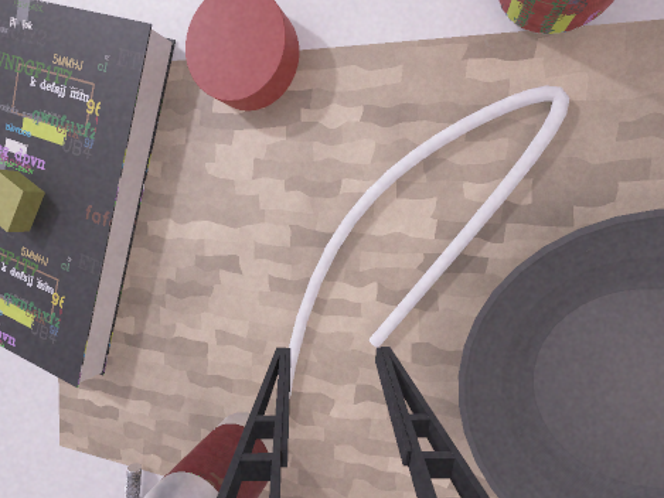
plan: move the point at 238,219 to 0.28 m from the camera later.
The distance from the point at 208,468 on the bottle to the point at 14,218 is 0.199 m.
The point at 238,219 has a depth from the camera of 0.242 m.
